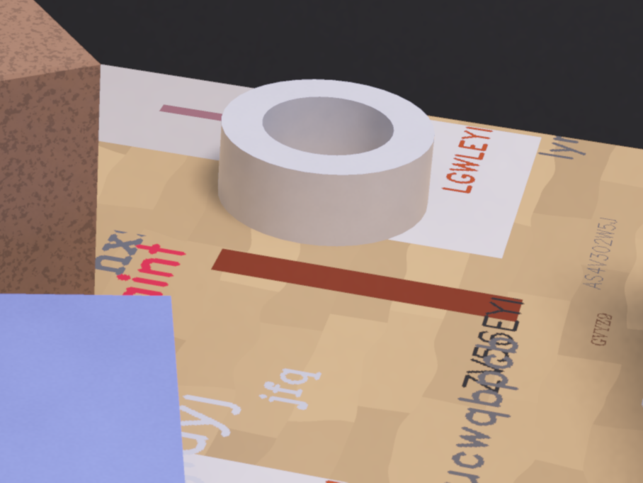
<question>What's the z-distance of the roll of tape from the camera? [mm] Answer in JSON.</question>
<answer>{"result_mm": 558}</answer>
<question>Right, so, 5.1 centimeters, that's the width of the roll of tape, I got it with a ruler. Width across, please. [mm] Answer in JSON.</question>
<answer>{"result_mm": 51}</answer>
